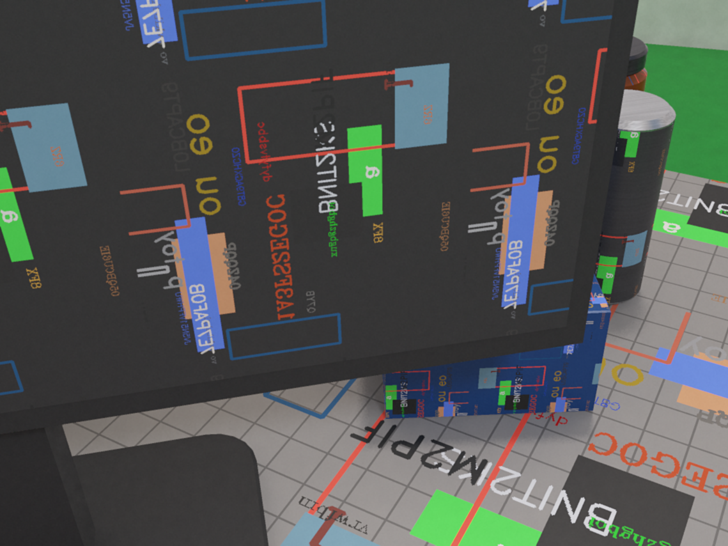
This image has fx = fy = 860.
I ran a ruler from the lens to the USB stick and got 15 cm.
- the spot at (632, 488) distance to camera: 44.7 cm
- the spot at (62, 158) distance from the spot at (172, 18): 5.8 cm
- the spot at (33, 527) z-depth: 37.5 cm
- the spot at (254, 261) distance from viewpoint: 30.8 cm
